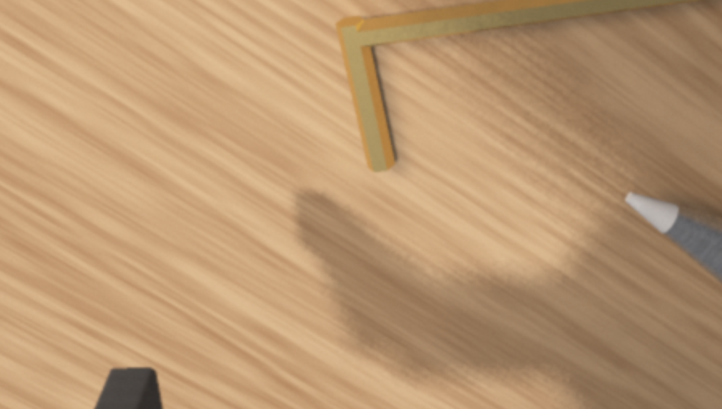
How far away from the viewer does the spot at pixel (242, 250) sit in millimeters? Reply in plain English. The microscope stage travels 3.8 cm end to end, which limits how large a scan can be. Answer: Seen from the camera, the spot at pixel (242, 250) lies at a depth of 220 mm.
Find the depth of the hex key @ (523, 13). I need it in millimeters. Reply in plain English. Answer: In camera coordinates, the hex key @ (523, 13) has a depth of 186 mm.
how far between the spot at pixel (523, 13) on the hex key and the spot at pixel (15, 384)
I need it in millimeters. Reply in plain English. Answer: The spot at pixel (523, 13) on the hex key and the spot at pixel (15, 384) are 127 mm apart.
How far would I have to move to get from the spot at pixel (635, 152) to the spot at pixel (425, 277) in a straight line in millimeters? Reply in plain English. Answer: Straight-line distance, the spot at pixel (635, 152) to the spot at pixel (425, 277): 46 mm.
